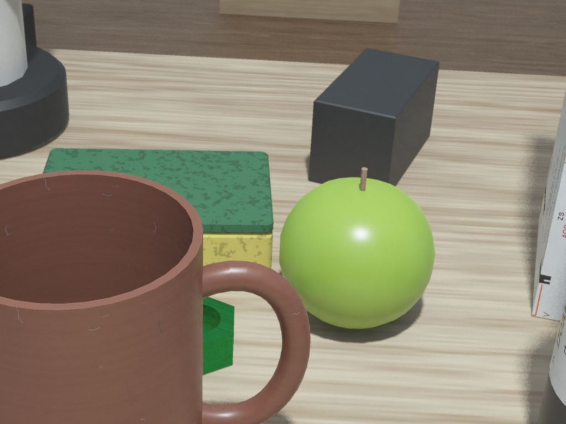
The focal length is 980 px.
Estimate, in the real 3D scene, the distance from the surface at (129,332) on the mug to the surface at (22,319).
1.2 in
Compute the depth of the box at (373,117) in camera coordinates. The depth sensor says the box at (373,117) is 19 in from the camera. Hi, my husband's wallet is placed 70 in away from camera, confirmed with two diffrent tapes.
19 in
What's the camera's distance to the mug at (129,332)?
10.3 in
